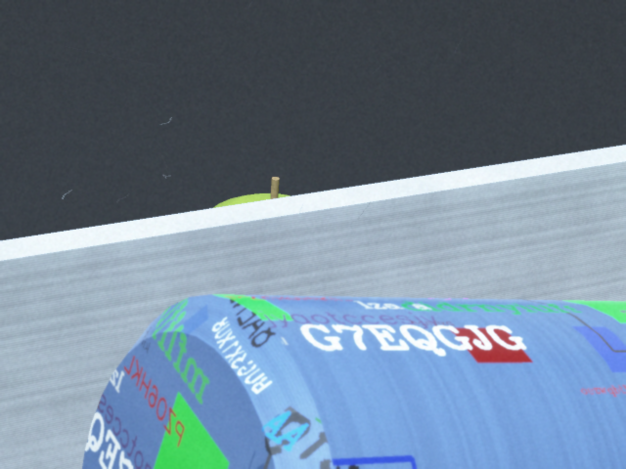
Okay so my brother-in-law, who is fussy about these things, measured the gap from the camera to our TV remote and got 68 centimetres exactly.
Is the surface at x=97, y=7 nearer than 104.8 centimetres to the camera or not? Yes.
